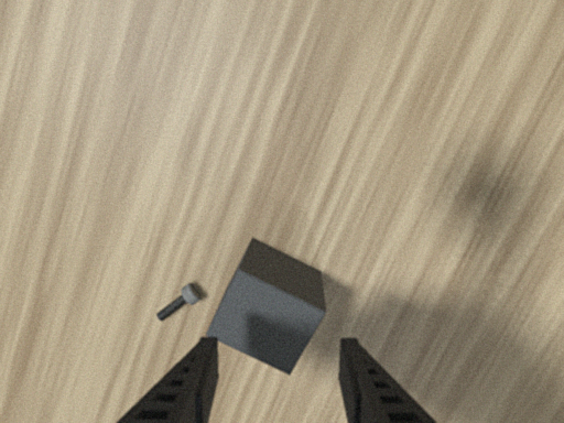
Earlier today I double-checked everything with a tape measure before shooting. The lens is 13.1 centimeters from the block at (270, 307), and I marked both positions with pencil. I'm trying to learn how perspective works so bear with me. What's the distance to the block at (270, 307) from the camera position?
Relative to the camera, the block at (270, 307) sits at a depth of 13.1 centimeters.

